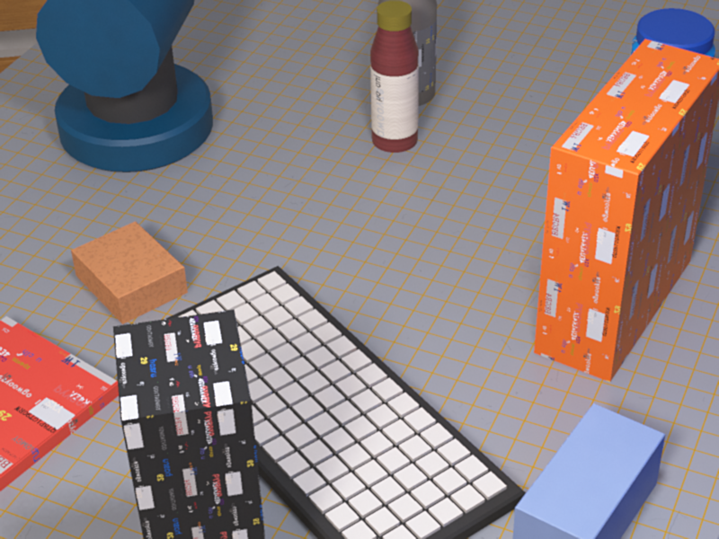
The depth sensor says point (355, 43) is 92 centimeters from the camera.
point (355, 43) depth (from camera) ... 92 centimeters
